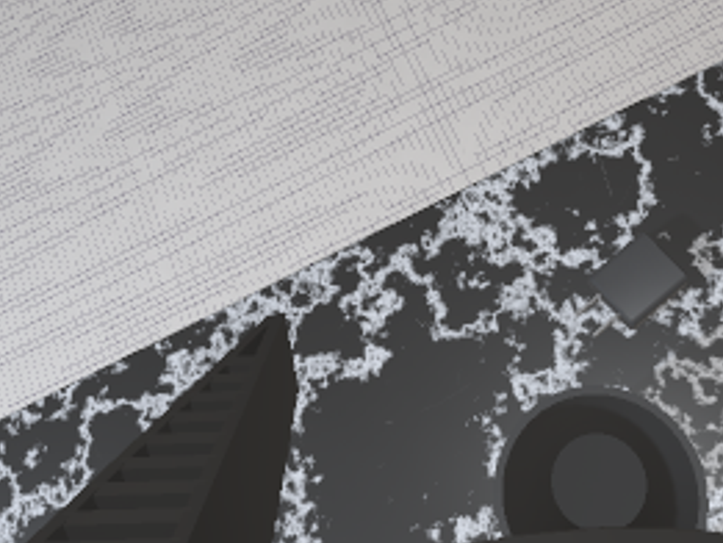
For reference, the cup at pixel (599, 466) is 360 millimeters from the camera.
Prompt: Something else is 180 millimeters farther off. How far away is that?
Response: 540 millimeters

